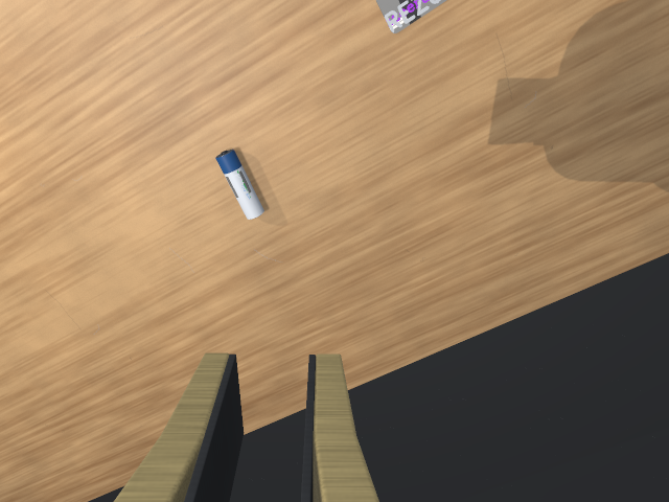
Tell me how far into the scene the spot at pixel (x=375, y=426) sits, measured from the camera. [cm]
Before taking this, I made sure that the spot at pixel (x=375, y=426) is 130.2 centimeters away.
130.2 centimeters, going by the figure you gave.

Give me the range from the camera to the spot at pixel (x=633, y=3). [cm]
The camera is 24.4 centimeters from the spot at pixel (x=633, y=3).

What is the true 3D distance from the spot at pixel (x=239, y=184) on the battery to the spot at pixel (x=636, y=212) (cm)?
It comes to 27.4 centimeters.

